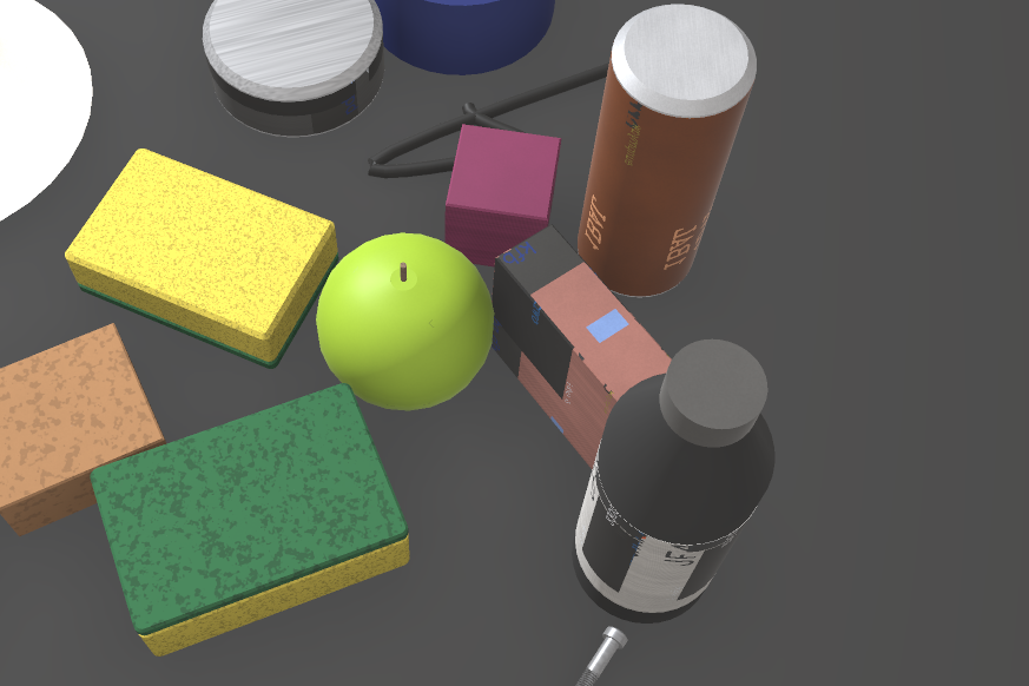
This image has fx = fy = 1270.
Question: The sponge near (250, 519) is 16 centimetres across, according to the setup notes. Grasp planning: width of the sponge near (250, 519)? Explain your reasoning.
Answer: Real size = 16.0 cm (given)
No estimate is needed, so the answer is 16.0 cm.
